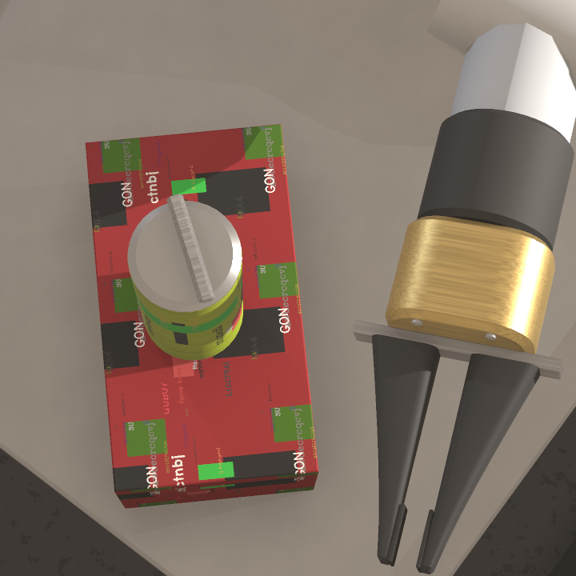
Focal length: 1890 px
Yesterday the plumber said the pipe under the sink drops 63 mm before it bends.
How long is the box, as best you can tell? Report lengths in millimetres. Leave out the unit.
201
